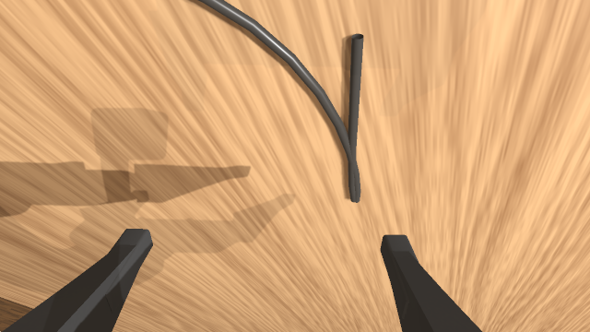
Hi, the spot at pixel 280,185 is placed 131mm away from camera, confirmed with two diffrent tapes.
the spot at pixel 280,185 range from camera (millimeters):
131
